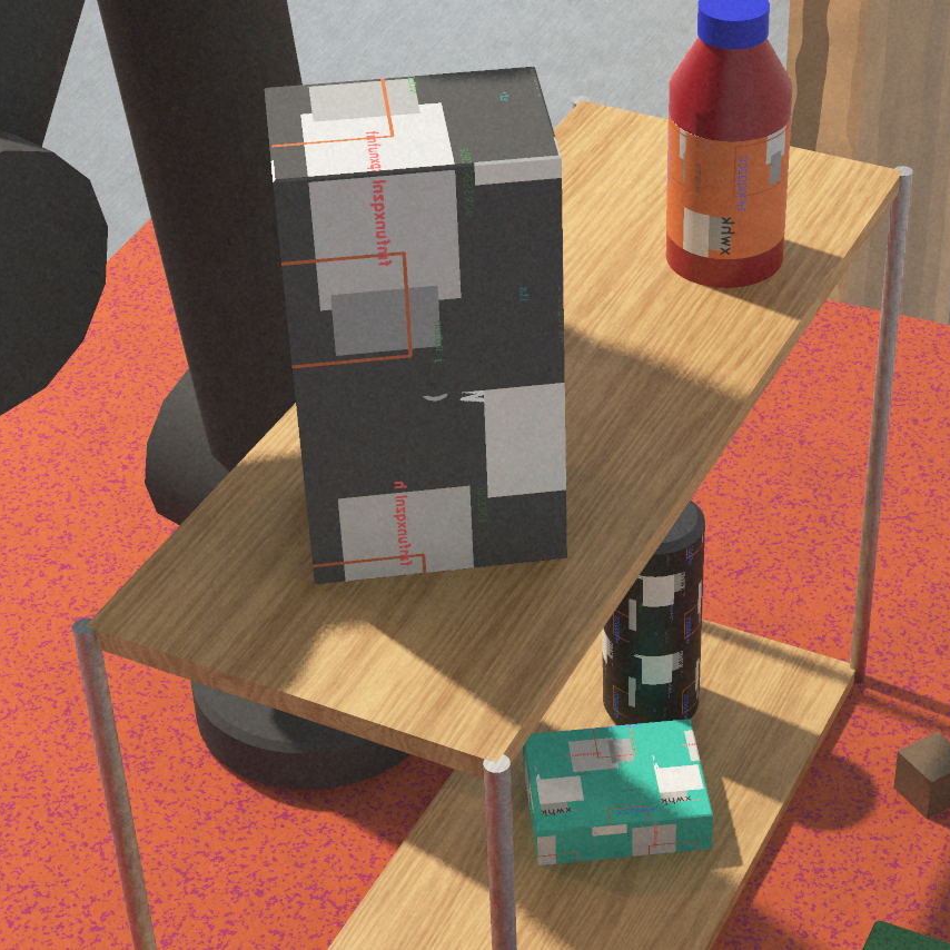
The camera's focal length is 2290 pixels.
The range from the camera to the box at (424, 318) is 79 cm.
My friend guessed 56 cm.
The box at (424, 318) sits 79 cm from the camera.
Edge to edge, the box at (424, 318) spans 9 cm.
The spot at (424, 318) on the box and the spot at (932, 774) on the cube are 51 cm apart.
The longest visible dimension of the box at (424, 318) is 18 cm.
